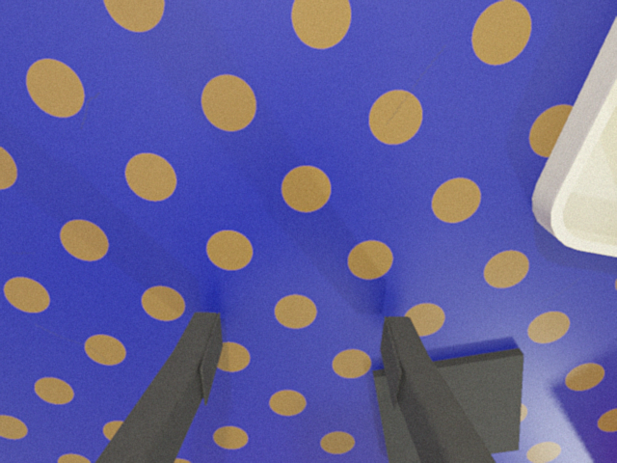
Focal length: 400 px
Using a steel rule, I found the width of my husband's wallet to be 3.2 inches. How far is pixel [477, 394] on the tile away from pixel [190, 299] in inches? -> Looks like 5.3 inches.
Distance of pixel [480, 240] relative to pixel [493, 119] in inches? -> The distance is about 1.8 inches.
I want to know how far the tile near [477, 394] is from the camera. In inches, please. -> About 7.2 inches from the camera.
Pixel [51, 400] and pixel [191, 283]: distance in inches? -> Estimated: 3.9 inches.
